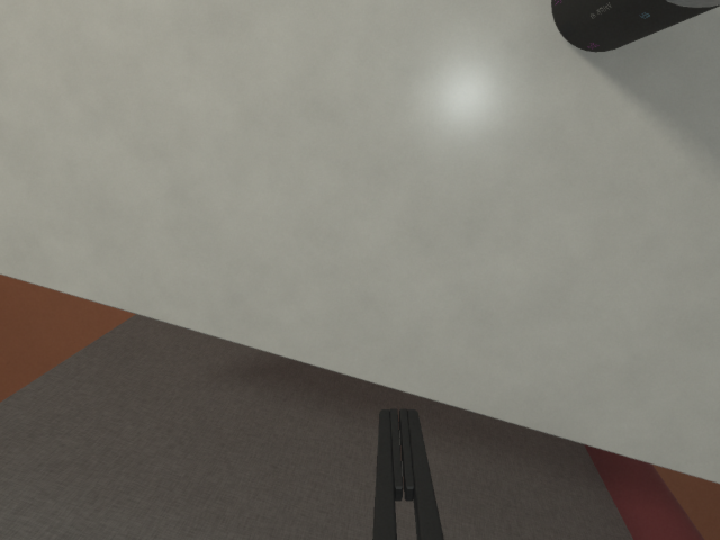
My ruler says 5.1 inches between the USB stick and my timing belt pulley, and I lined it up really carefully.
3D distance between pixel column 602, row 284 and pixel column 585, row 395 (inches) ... 3.8
